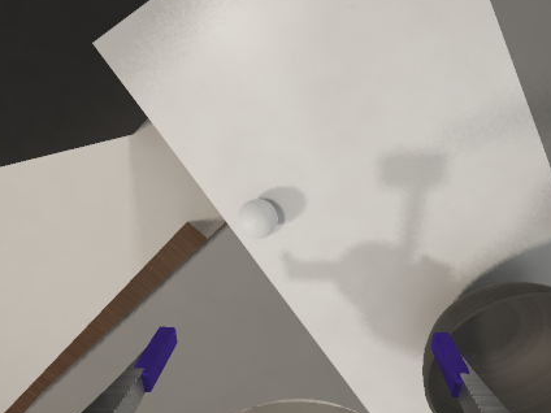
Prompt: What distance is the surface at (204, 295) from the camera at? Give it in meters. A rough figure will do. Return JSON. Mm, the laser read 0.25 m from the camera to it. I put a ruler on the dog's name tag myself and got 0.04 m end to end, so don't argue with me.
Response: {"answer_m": 0.25}

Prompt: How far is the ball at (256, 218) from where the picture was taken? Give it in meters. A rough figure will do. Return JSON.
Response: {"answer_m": 0.2}

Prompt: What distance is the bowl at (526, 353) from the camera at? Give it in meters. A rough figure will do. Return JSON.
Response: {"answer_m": 0.23}

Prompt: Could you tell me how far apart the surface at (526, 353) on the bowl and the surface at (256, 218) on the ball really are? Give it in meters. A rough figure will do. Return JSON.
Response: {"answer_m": 0.23}

